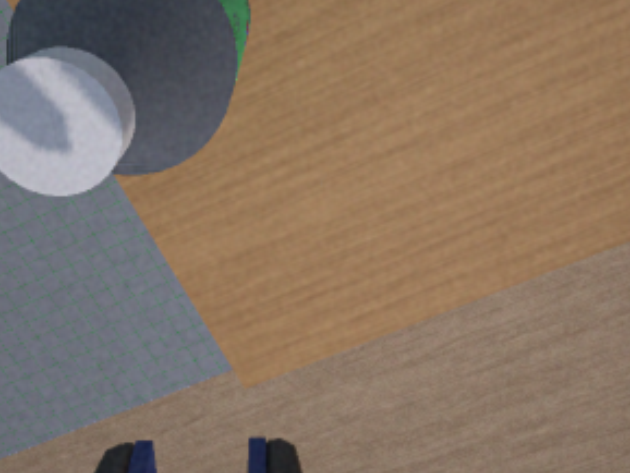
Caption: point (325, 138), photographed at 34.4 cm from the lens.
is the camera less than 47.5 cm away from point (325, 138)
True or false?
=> true
